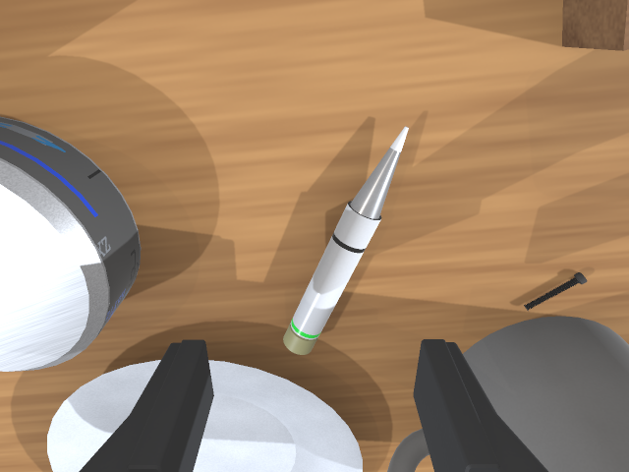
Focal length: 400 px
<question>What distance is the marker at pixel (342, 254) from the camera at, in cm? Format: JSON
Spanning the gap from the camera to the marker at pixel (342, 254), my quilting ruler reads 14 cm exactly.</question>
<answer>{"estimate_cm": 14}</answer>
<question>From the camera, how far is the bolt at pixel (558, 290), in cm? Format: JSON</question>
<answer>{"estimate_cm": 15.9}</answer>
